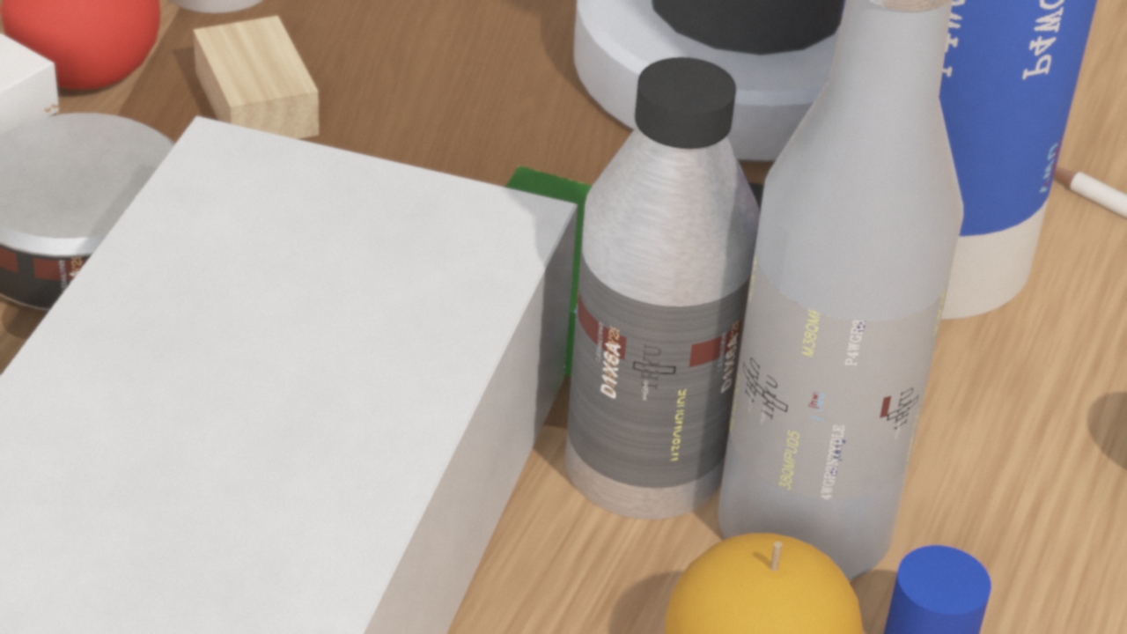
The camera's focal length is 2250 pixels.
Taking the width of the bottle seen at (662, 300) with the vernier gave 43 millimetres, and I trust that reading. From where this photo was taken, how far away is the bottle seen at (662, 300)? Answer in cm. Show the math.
Real size ≈ 4.3 cm, as given
Edge pixels: (579, 275), (747, 299)
Size in pixels = √((747 − 579)² + (299 − 275)²) = 170 px
Distance from the camera = focal length × real size ÷ size in pixels = 2250 × 4.3 ÷ 170 = 56.9 cm
